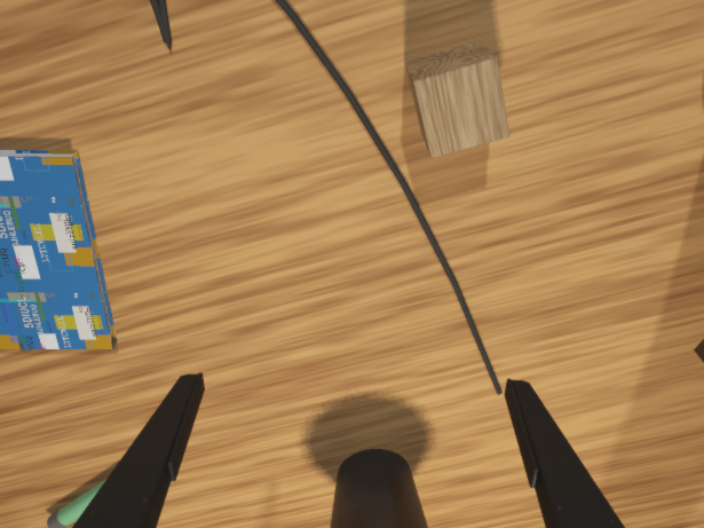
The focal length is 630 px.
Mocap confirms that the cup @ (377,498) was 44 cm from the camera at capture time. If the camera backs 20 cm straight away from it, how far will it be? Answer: 64 cm
